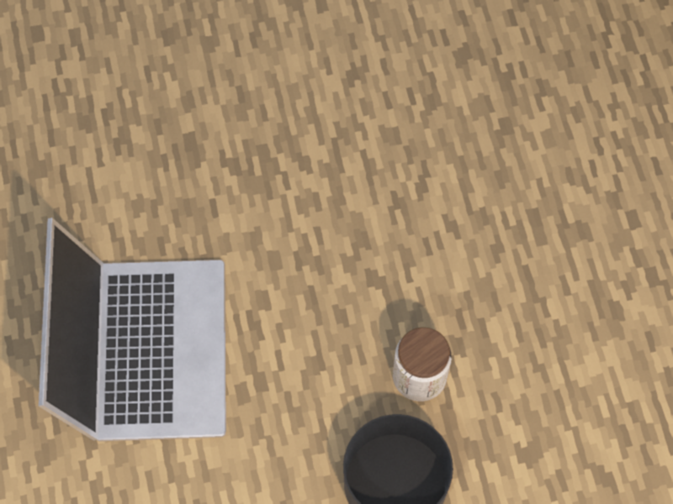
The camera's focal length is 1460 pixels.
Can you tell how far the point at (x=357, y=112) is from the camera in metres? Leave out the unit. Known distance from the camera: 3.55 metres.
3.55

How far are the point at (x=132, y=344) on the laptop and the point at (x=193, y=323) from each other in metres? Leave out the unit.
0.14

